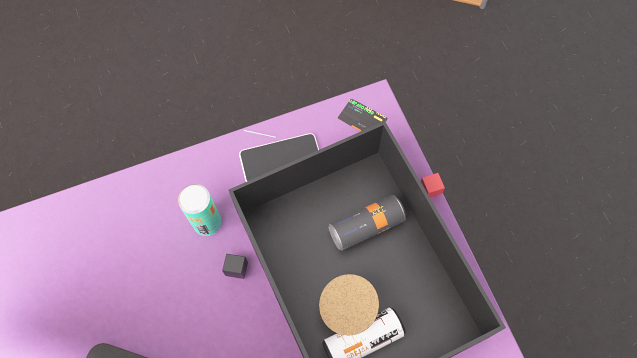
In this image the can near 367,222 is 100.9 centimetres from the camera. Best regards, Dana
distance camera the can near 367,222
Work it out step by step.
Depth: about 100.9 cm (given)
Answer: 100.9 cm
